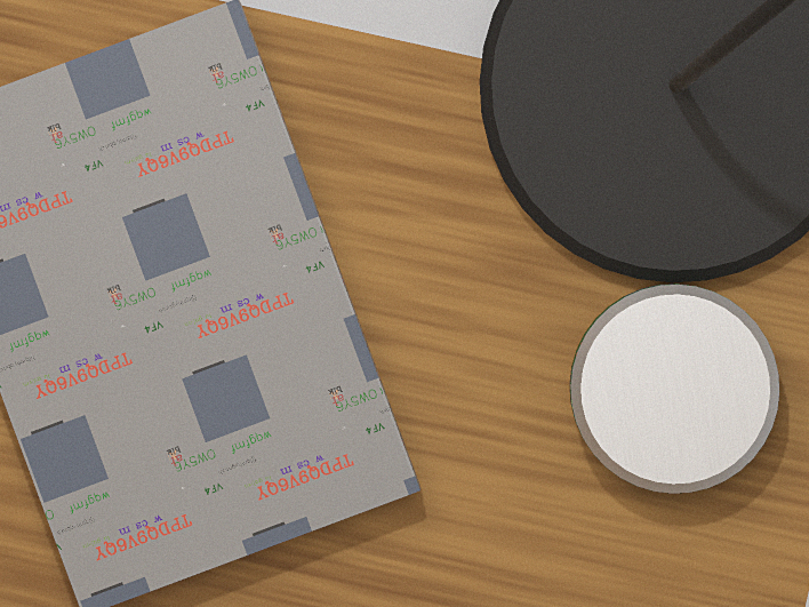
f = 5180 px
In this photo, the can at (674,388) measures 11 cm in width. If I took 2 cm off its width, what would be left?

9 cm

